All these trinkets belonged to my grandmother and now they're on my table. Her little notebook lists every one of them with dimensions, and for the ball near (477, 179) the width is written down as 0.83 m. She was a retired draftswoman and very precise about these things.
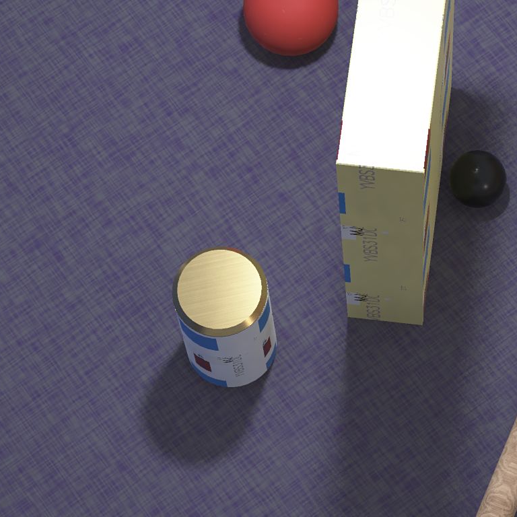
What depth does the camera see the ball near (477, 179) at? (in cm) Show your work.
0.83 m can't be right, so I'll go by the picture.
Real size ~ 4.2 cm
Opposite edges: (448, 179), (505, 179)
Apparent size = 505 - 448 = 57 px
Focal length ~ 2360 px
Depth = focal length * real size / apparent size = 2360 * 4.2 / 57 = 173.9 cm
